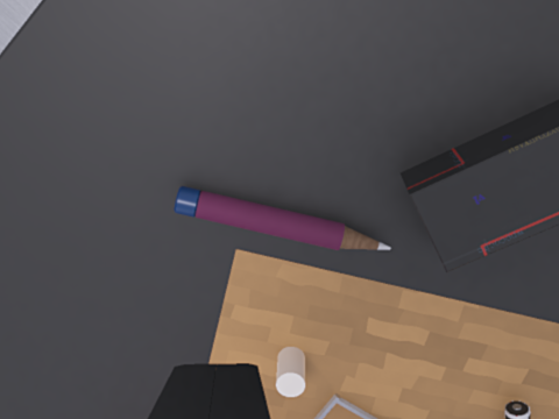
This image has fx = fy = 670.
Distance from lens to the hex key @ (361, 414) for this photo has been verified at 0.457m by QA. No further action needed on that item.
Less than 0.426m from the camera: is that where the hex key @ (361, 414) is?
Nope.

